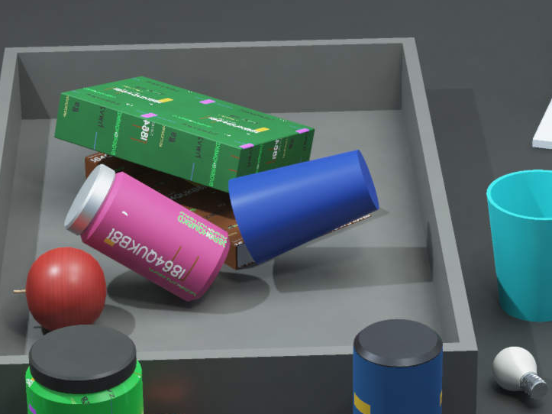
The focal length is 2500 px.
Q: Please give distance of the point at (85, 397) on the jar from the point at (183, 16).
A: ~0.94 m
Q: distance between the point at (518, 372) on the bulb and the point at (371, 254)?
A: ~0.26 m
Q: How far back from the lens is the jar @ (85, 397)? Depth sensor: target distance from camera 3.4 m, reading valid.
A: 3.4 m
